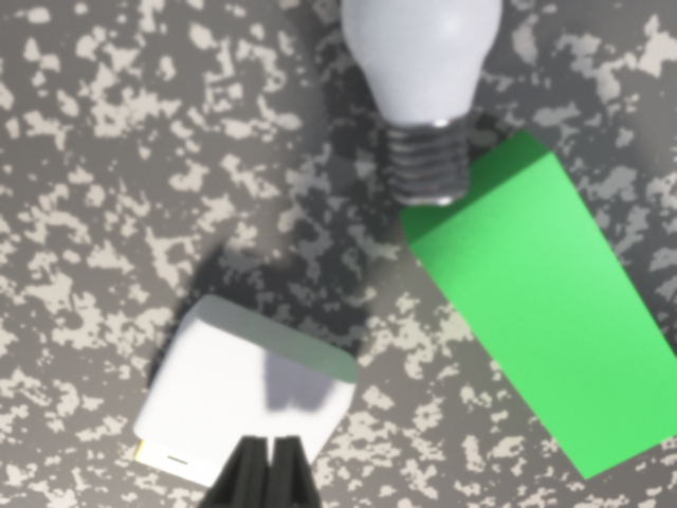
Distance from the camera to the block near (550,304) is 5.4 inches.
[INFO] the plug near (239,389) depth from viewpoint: 6 inches
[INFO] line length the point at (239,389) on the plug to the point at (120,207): 2.1 inches
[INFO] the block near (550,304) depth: 5.4 inches
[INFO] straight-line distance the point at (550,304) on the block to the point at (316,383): 2.3 inches
